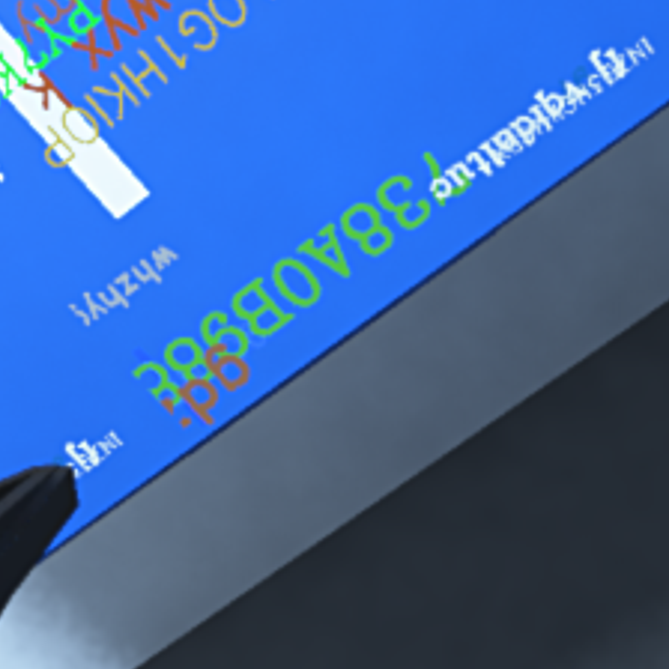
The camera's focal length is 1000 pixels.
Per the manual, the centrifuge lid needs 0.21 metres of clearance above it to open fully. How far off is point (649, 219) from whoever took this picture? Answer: Approximately 0.962 metres
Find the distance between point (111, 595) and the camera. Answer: Approximately 1.217 metres
